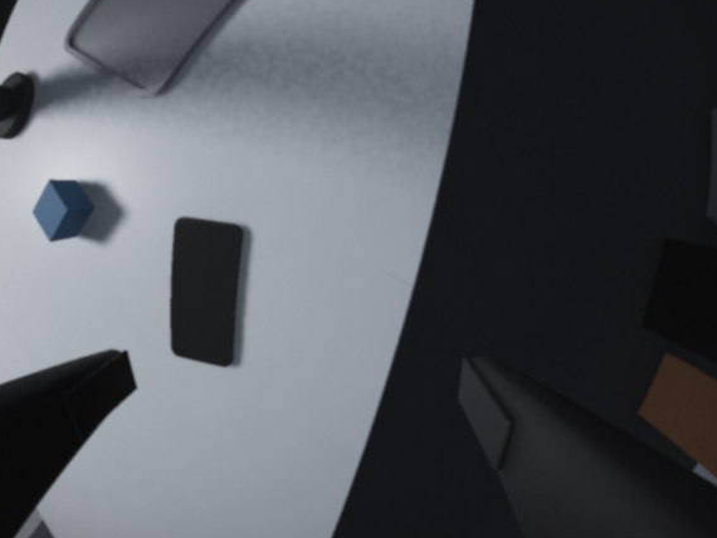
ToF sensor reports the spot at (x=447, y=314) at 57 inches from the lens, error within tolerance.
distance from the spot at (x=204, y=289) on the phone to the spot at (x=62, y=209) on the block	7.6 inches
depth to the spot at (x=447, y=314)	57 inches
